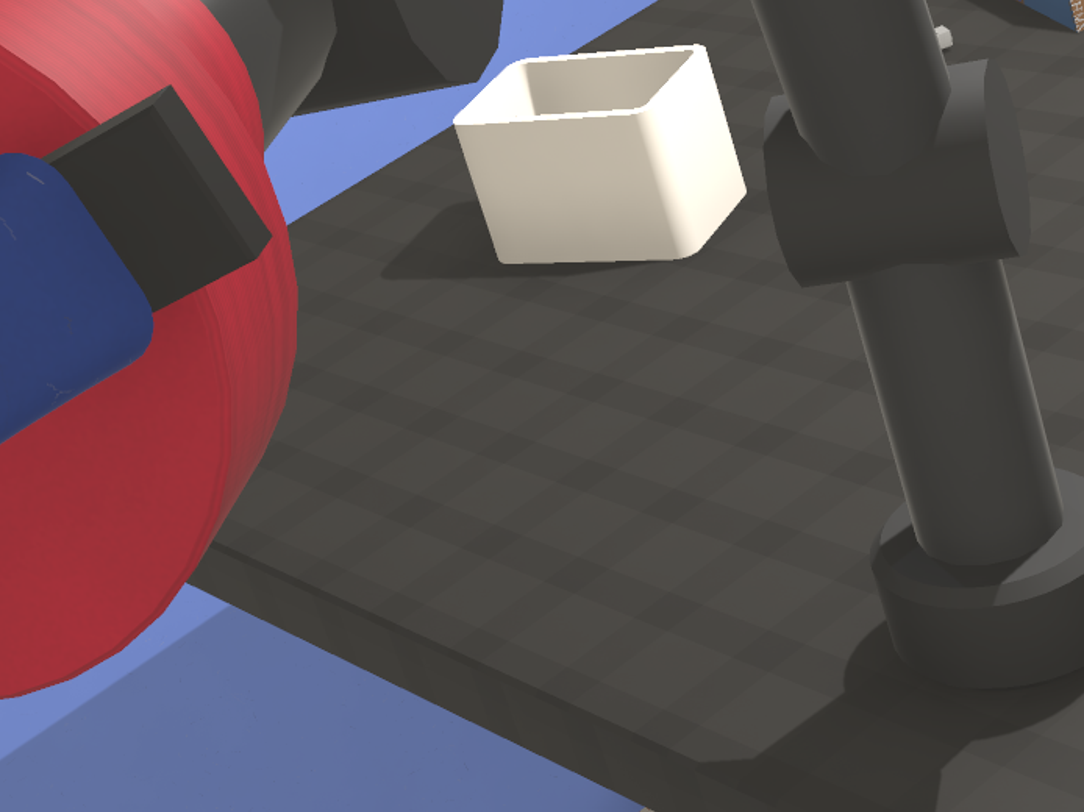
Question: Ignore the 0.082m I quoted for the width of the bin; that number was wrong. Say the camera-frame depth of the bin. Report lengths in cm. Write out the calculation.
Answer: Physical size ~ 10.5 cm
Opposite edges: (470, 169), (733, 147)
Size in the image = sqrt((733 - 470)**2 + (169 - 147)**2) = 264 px
Focal length ~ 2710 px
Depth = focal length * physical size / size in the image = 2710 * 10.5 / 264 = 107.8 cm
